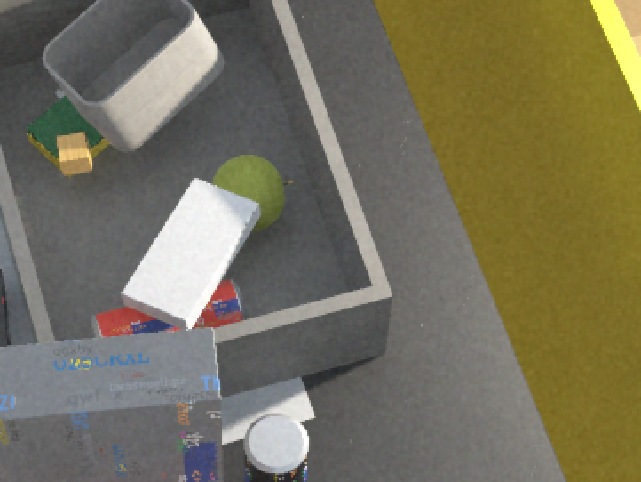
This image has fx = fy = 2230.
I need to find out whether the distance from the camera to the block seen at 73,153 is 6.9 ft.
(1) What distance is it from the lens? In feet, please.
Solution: around 6.6 ft
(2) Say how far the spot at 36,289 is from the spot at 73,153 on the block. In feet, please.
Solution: around 0.6 ft
